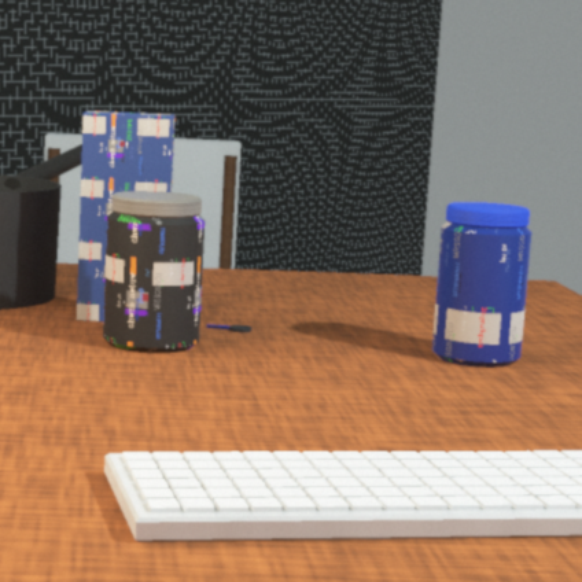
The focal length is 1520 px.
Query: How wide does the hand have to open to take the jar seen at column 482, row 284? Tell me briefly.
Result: 2.9 inches, roughly.
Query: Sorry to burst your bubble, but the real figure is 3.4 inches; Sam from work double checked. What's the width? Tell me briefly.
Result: From what you told me, 3.4 inches.
